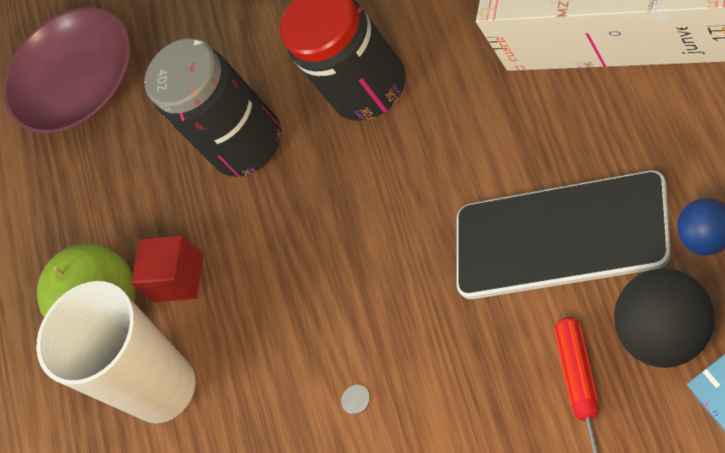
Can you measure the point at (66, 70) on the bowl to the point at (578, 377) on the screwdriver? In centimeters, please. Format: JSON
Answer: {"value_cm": 58.7}
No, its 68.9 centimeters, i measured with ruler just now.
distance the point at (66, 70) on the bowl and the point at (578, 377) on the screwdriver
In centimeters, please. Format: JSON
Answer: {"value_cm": 68.9}
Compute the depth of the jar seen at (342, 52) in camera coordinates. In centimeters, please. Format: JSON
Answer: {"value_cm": 149}
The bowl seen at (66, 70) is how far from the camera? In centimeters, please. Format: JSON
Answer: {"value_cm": 176.1}
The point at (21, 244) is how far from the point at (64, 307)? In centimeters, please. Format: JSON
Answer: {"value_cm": 24.3}
